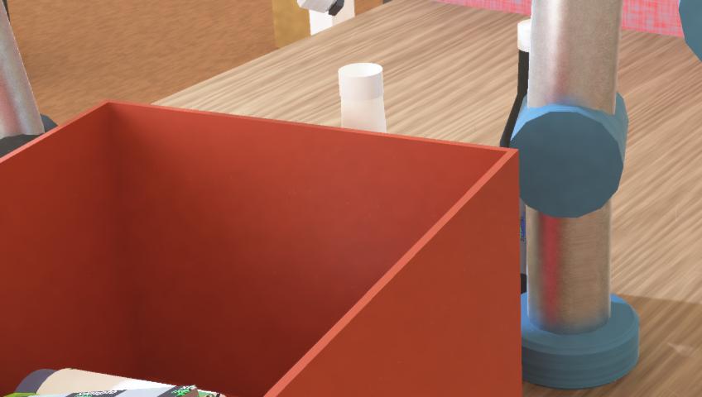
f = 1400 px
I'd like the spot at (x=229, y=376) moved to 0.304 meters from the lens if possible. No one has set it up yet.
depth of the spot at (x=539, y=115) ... 0.922 meters.
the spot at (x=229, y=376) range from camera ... 1.003 meters.
